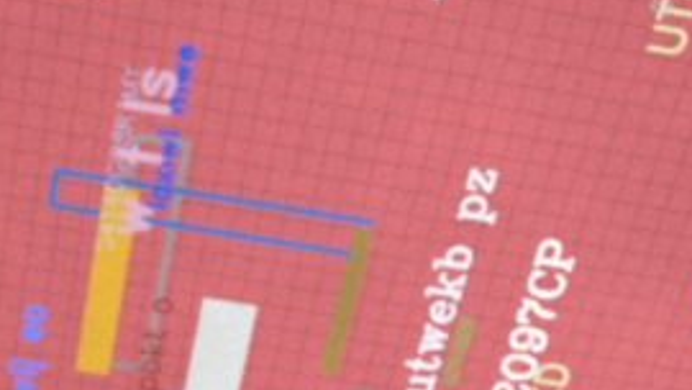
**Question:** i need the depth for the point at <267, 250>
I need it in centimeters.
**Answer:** 49

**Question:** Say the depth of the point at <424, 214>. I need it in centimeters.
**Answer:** 49.3

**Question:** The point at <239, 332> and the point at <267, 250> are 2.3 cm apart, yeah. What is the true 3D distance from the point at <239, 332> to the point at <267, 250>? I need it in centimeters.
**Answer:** 2.3

